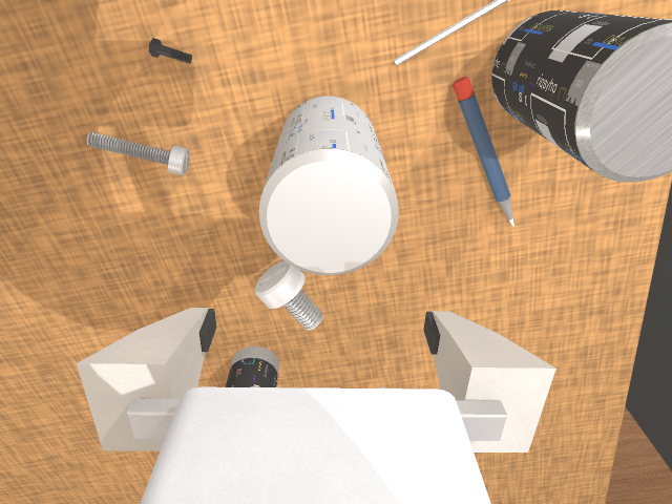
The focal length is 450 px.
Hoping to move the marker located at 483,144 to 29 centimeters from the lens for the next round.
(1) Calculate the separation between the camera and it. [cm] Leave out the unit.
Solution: 30.5
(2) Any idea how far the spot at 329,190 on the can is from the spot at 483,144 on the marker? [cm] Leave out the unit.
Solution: 15.4
